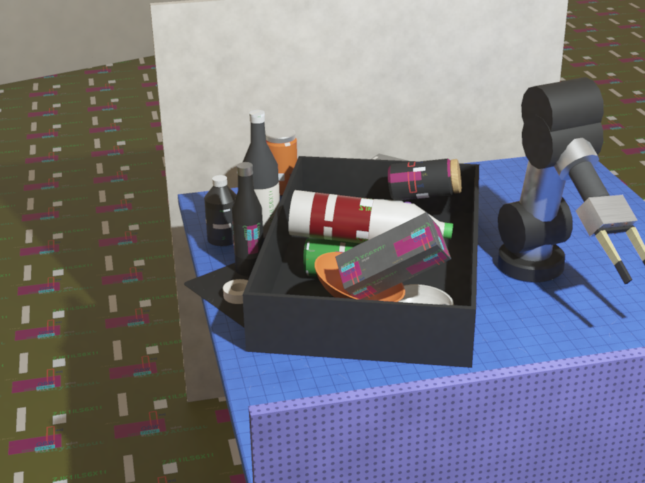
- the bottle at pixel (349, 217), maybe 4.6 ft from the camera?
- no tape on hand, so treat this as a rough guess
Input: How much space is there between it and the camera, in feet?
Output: 6.4 ft, roughly.
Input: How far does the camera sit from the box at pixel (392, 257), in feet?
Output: Close to 5.9 ft.
